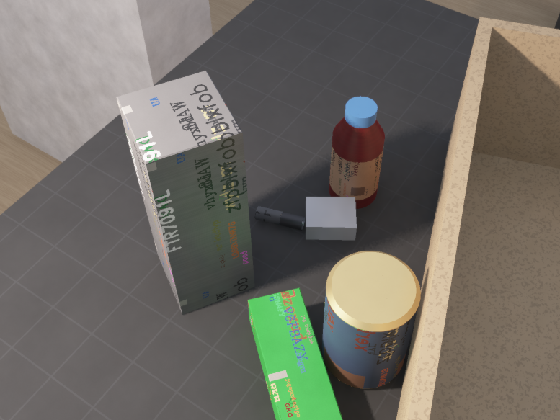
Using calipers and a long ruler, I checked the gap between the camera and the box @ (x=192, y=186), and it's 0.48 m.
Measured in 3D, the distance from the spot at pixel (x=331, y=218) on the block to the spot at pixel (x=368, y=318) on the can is 0.17 m.
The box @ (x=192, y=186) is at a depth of 0.48 m.
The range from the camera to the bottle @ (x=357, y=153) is 0.604 m.
